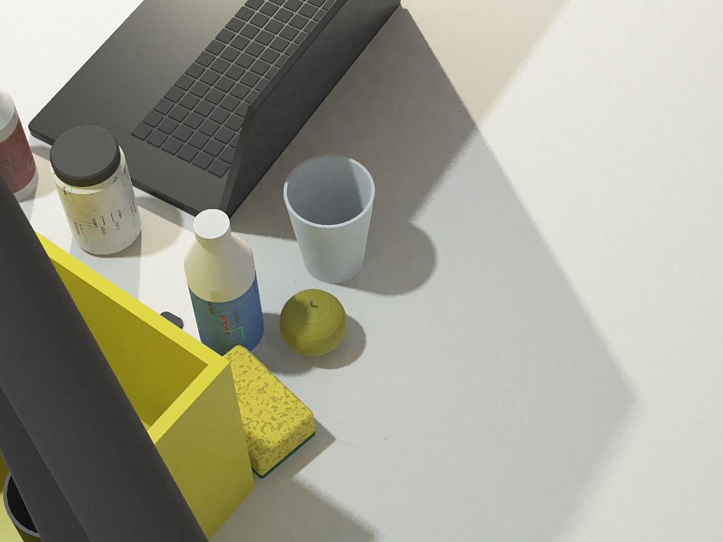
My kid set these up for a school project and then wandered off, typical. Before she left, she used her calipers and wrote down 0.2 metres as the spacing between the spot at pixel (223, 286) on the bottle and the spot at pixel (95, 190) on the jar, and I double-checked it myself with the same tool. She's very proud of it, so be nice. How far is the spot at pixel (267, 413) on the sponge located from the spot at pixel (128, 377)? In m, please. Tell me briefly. I get 0.14 metres.
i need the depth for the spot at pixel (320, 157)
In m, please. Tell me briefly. The depth is 1.415 metres.
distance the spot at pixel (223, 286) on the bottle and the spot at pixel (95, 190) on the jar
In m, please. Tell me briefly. 0.2 metres
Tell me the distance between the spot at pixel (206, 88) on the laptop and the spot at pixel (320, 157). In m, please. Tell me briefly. I get 0.262 metres.
